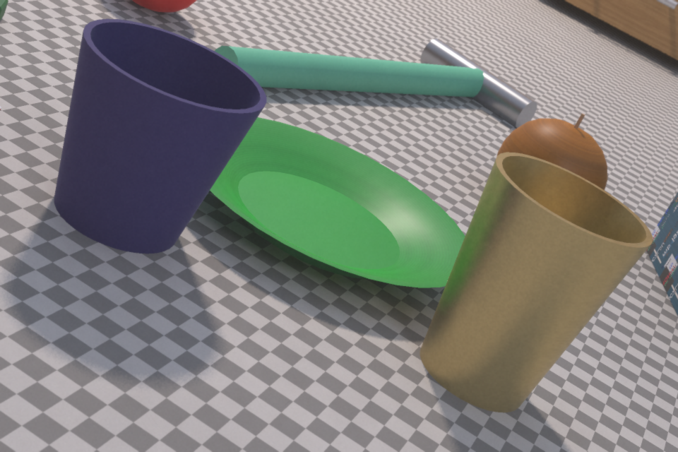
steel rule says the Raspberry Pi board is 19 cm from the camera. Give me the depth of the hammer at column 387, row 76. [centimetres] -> 81.7 cm.
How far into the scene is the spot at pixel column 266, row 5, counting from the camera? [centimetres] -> 92.4 cm.
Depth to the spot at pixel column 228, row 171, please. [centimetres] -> 56.6 cm.
